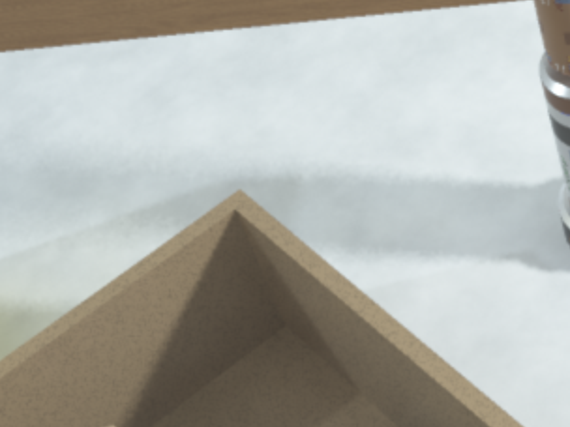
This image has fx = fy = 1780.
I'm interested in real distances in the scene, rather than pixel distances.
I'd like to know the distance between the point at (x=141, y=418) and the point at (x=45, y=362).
Around 9.9cm, point to point.

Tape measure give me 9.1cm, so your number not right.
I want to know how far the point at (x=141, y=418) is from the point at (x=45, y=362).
Straight line: 9.1cm.

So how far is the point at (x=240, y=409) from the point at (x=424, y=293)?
It comes to 13.5cm.

